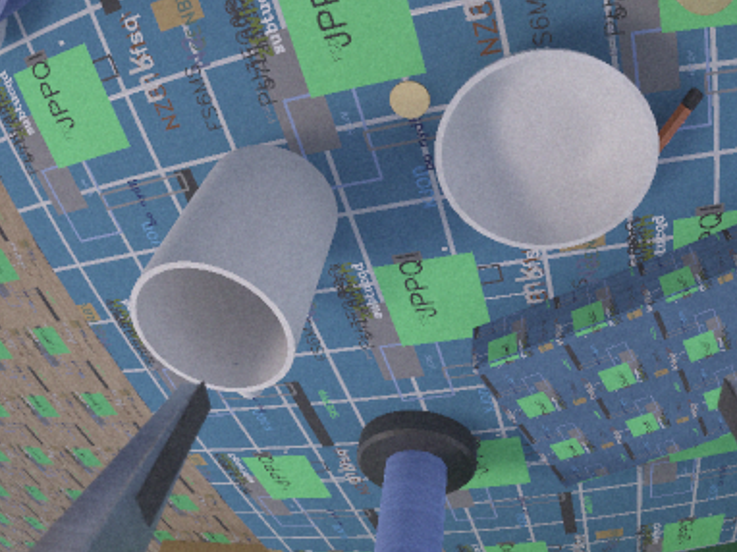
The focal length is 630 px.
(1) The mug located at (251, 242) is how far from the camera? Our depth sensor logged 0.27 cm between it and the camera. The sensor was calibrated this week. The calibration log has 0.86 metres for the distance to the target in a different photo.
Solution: I think there's been a mix-up: it looks like 0.267 metres, not 0.27 cm.
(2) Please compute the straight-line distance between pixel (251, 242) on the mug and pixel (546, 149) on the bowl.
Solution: About 0.149 metres
